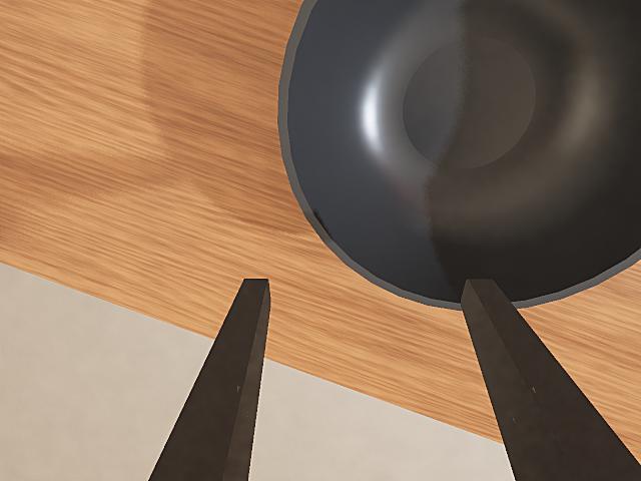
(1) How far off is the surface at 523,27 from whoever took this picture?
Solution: About 13.5 centimeters
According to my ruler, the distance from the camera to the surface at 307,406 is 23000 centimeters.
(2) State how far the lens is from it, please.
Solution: It looks closer to 121.4 centimeters, so I'd double-check that 23000 centimeters.
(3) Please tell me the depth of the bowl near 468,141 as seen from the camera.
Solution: About 15.4 centimeters
